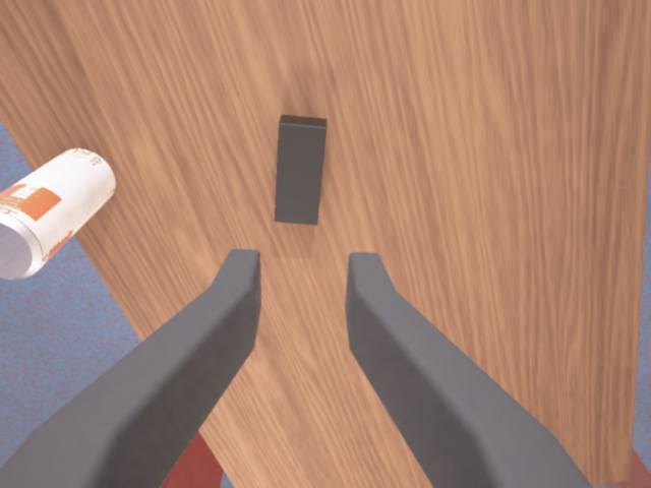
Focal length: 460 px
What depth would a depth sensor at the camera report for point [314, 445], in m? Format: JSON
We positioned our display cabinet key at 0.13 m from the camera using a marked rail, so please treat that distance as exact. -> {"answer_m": 0.61}
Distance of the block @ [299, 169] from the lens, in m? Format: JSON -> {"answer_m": 0.39}
